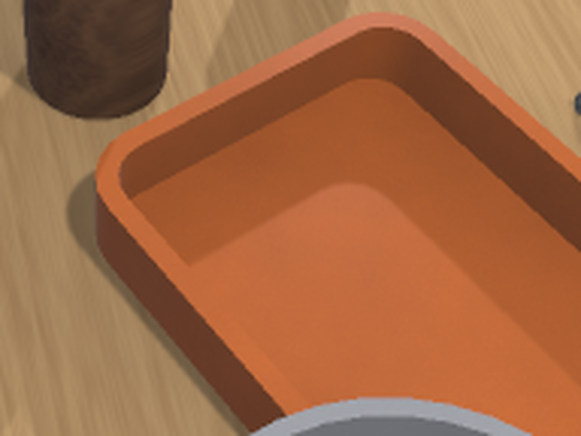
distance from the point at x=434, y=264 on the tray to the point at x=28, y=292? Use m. About 0.102 m
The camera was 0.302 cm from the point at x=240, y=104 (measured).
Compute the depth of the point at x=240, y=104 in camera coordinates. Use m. Roughly 0.302 m. The 0.302 cm figure must have the wrong number or unit.
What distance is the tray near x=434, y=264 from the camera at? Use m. About 0.297 m
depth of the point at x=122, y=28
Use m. About 0.292 m
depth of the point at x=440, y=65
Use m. About 0.317 m
